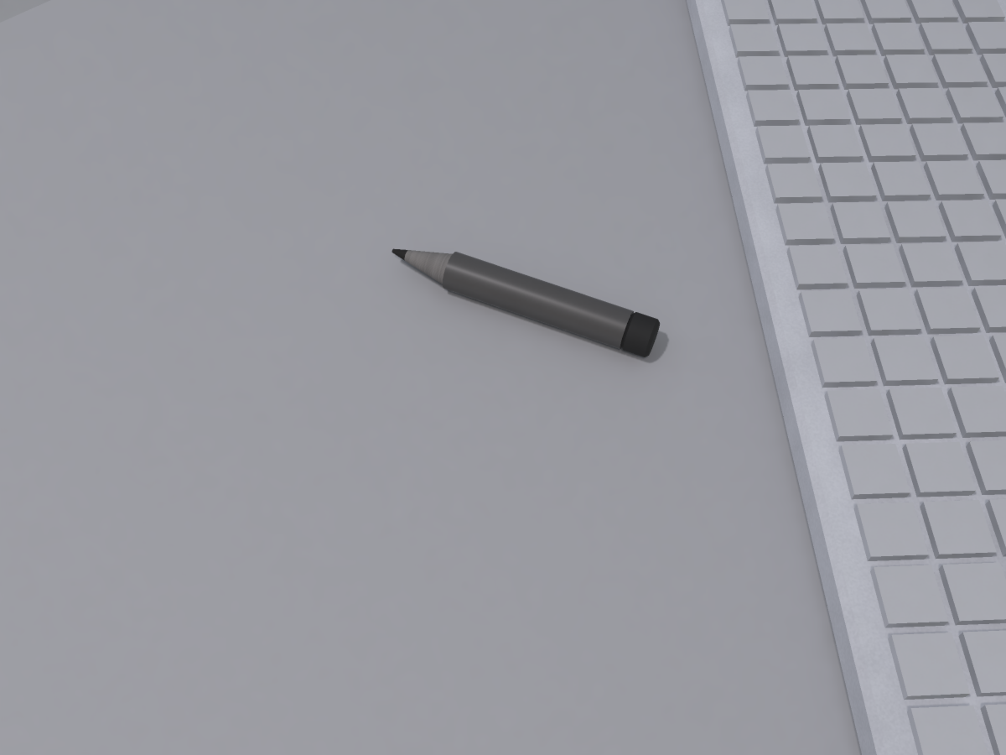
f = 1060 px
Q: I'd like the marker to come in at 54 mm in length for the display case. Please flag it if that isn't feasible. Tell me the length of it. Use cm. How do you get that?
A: Depth ~ 34.5 cm
Opposite edges: (393, 251), (655, 339)
Span in the image = sqrt((655 - 393)**2 + (339 - 251)**2) = 276 px
Physical span = depth * span in the image / focal length = 34.5 * 276 / 1060 = 9.0 cm
